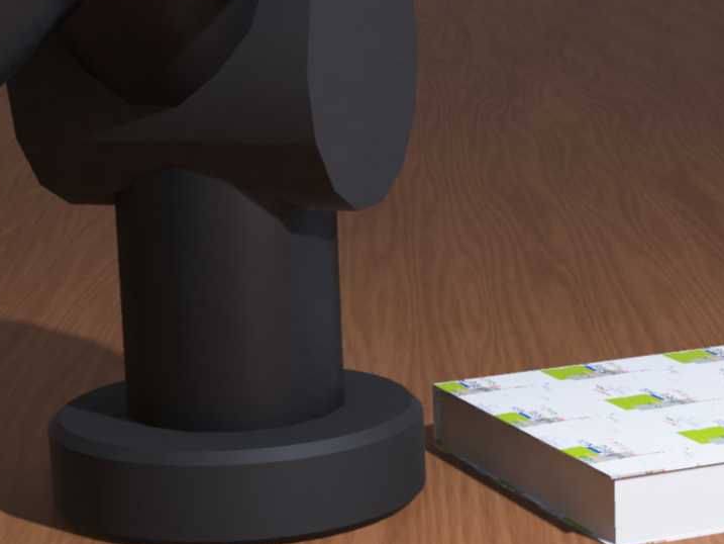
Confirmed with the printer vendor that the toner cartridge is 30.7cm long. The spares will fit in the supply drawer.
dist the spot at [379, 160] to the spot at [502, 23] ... 222.7cm
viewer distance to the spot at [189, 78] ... 75.3cm
